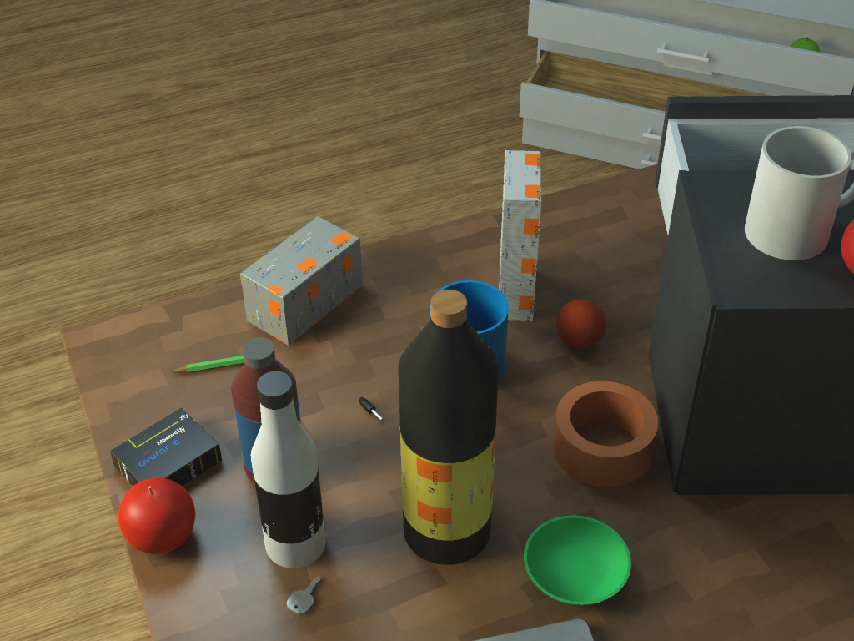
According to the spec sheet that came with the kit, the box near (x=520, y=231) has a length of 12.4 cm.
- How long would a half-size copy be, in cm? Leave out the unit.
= 6.2
